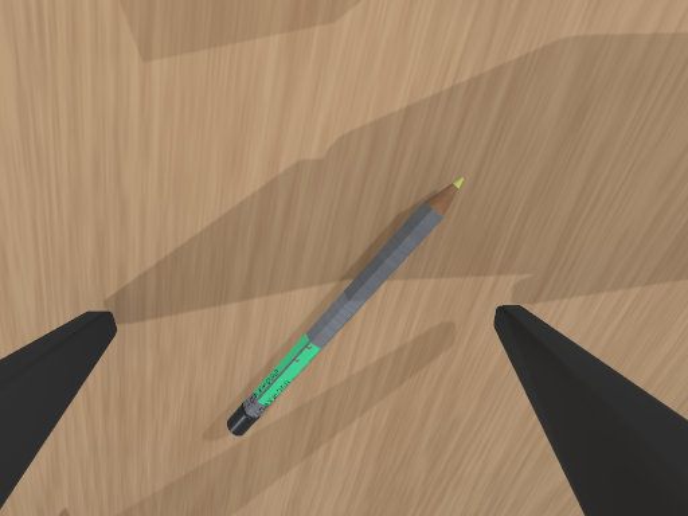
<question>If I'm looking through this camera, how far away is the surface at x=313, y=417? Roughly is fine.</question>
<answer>The distance between the lens and the surface at x=313, y=417 is 14 cm.</answer>
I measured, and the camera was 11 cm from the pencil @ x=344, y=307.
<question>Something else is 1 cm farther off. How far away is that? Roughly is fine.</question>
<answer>That comes to 12 cm.</answer>
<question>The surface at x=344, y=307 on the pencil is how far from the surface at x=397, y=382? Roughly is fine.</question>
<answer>A straight line from the surface at x=344, y=307 on the pencil to the surface at x=397, y=382 would be 4 cm long.</answer>
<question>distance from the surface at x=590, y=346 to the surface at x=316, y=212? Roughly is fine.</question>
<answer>A string stretched from the surface at x=590, y=346 to the surface at x=316, y=212 would measure 10 cm.</answer>
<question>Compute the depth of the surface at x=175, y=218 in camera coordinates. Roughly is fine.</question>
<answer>The surface at x=175, y=218 is at a depth of 10 cm.</answer>
